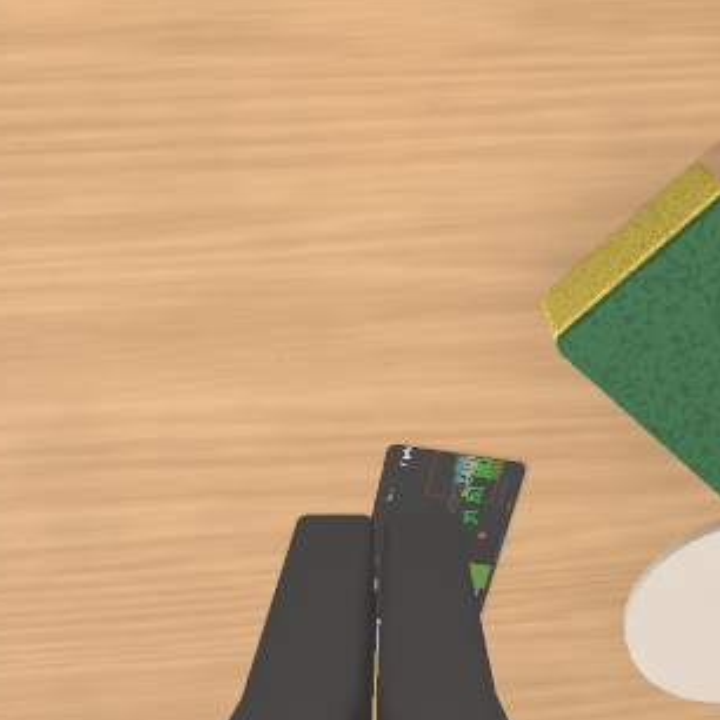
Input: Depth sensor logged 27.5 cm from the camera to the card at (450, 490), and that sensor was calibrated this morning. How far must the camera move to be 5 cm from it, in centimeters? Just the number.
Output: 22.5
